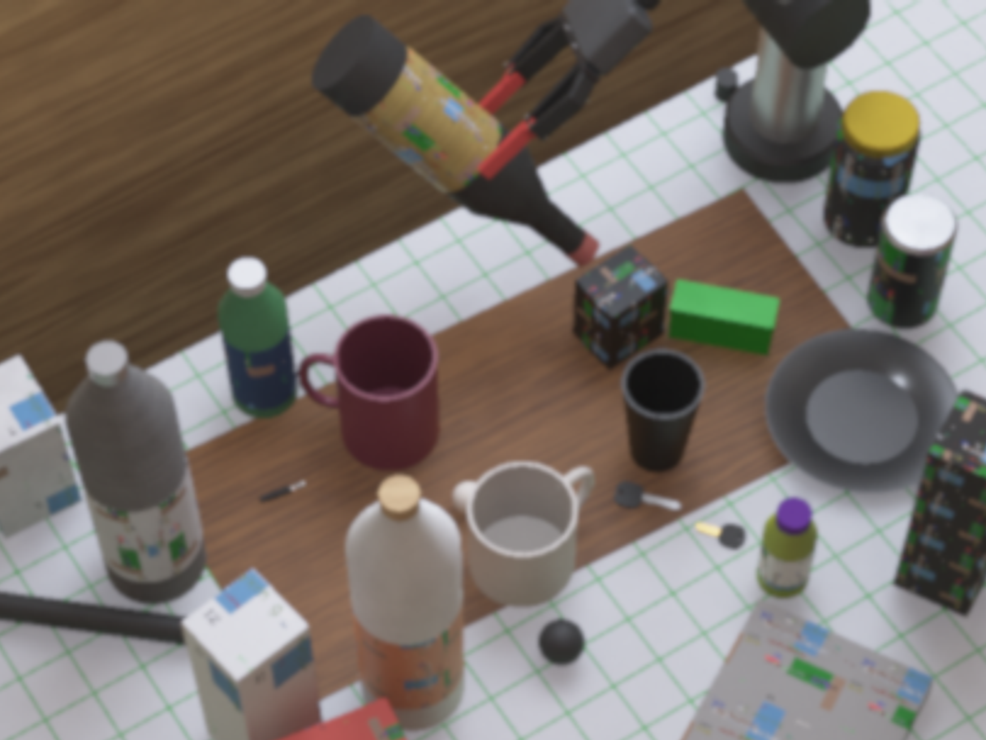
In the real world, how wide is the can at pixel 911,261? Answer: 6 centimeters.
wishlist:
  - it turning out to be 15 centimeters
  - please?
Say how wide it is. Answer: 6 centimeters.
